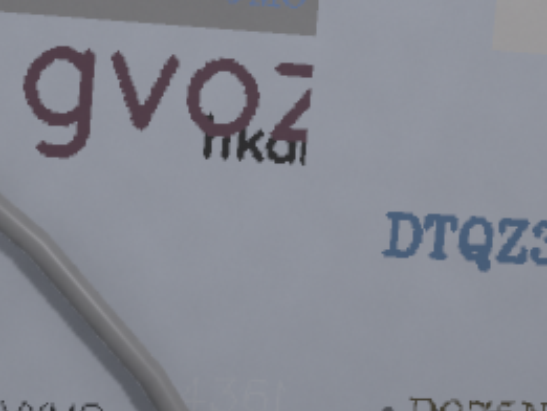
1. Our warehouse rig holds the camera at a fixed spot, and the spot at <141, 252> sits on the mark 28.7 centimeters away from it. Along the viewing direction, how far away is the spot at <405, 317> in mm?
306 mm
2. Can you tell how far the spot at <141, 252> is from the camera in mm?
287 mm
